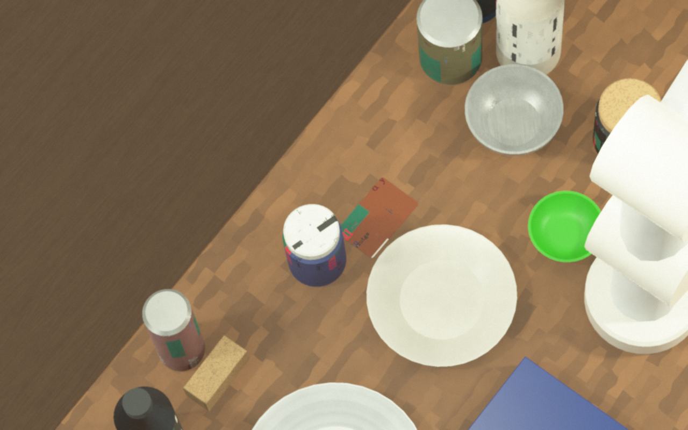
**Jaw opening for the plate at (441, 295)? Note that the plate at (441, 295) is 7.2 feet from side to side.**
It looks closer to 0.5 feet, so I'd double-check that 7.2 feet.

